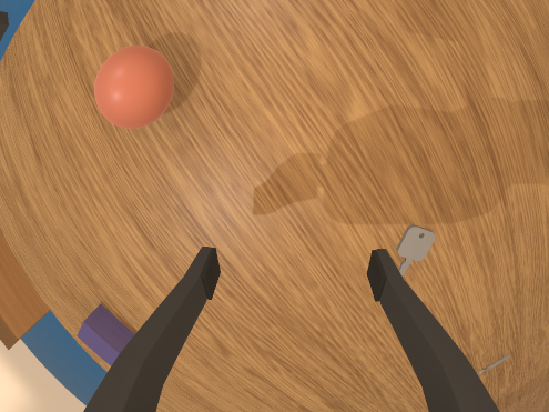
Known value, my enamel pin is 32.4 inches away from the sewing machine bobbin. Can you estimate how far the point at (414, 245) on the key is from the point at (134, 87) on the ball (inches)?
7.7 inches.
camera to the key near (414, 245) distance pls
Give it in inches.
6.3 inches.
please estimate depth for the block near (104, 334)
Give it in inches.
7.9 inches.
